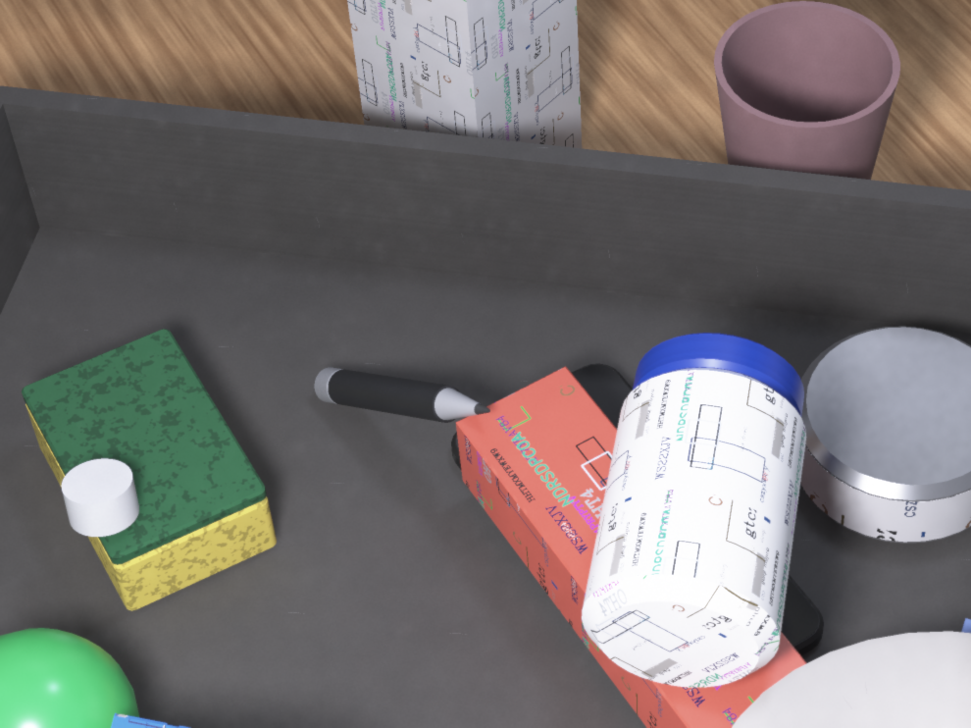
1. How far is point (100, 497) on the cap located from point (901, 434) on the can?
29.2 cm
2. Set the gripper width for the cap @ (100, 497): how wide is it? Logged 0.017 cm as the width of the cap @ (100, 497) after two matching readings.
That 0.017 cm doesn't fit this picture. I'd estimate 2.4 cm.
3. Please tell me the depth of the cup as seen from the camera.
95.7 cm
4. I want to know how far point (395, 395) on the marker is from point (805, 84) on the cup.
22.6 cm
